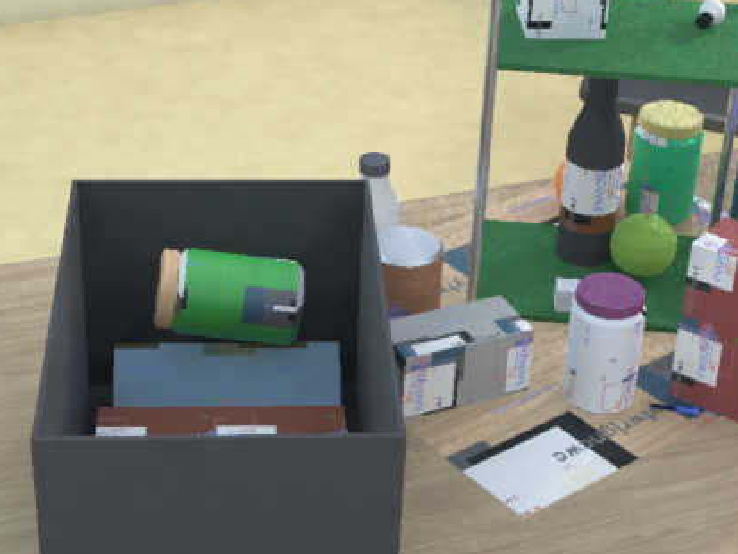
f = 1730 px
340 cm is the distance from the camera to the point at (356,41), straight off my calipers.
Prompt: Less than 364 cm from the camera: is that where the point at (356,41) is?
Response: Yes

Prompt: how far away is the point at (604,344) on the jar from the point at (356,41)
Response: 213 cm

